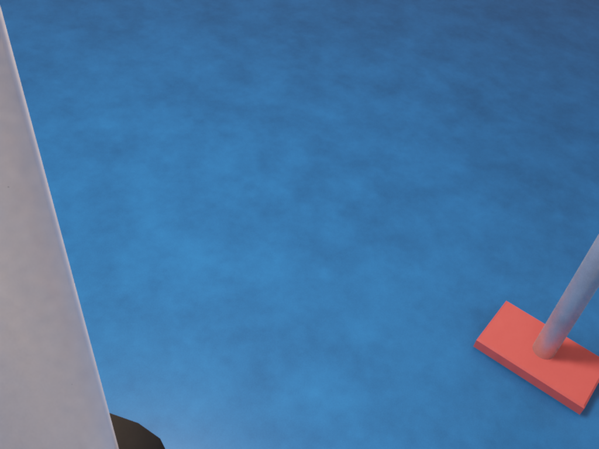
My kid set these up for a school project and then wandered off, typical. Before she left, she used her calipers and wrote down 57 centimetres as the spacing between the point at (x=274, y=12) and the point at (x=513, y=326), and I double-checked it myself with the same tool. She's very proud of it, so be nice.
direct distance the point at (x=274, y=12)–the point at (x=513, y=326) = 57 centimetres
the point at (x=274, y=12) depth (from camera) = 96 centimetres
